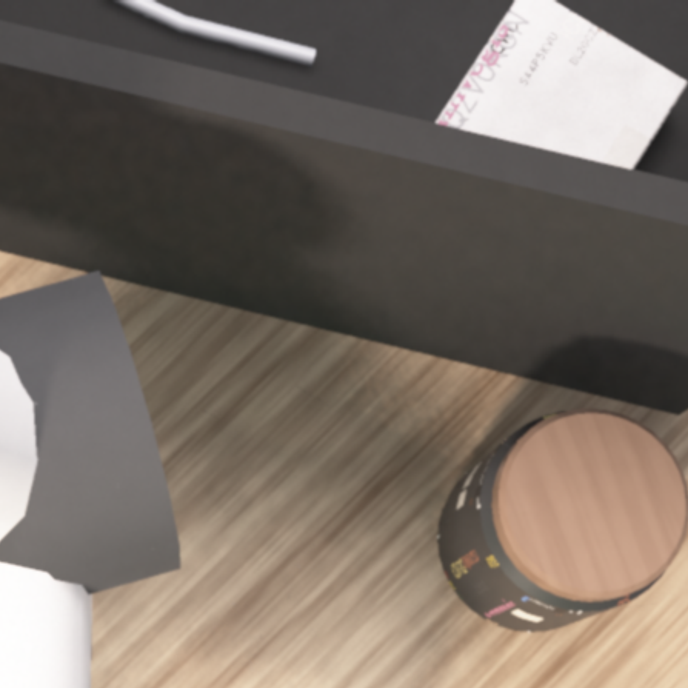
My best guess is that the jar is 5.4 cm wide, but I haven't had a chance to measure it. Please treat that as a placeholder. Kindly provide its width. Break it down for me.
Depth ~ 70.0 cm
Endpoints: (526, 423), (597, 612)
Size in pixels = sqrt((597 - 526)**2 + (612 - 423)**2) = 202 px
Focal length ~ 2100 px
Actual size = depth * size in pixels / focal length = 70.0 * 202 / 2100 = 6.7 cm
